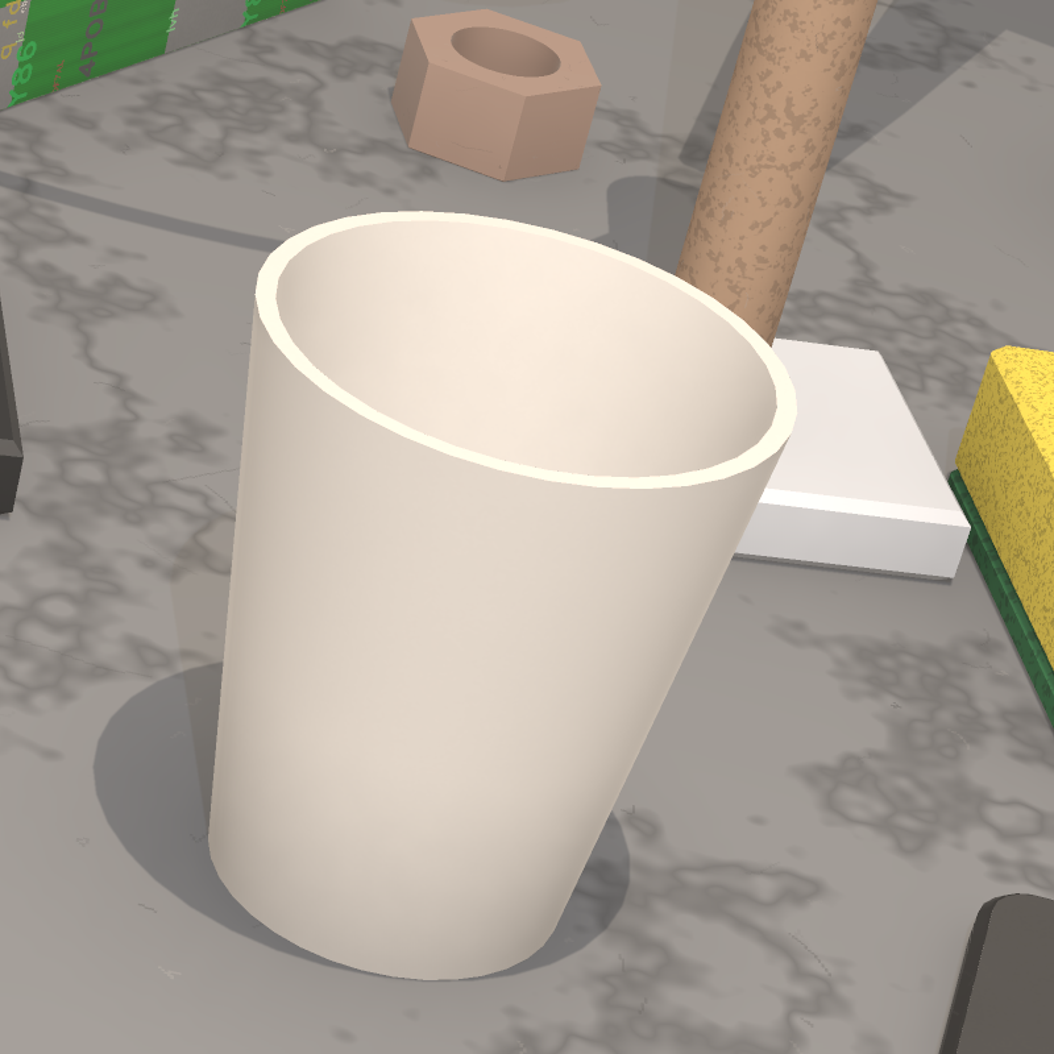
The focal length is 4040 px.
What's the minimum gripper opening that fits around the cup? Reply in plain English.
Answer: 69 mm or so.
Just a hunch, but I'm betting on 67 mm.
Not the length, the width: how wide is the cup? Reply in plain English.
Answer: It's about 69 mm across.
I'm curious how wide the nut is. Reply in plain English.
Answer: About 43 mm across.
